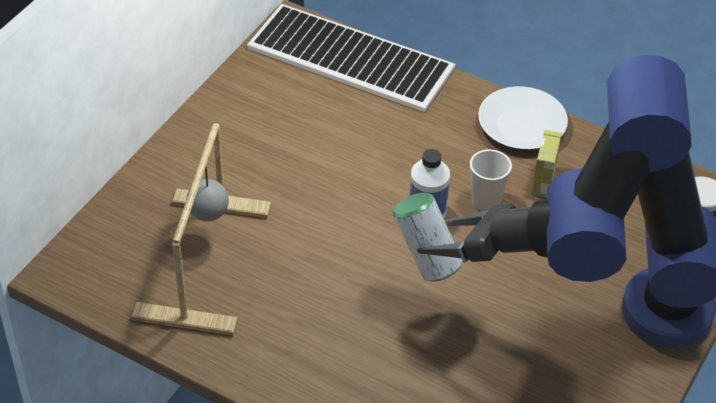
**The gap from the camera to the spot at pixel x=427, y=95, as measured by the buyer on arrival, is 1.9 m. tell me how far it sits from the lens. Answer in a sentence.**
The z-distance from the camera to the spot at pixel x=427, y=95 is 1.9 m.

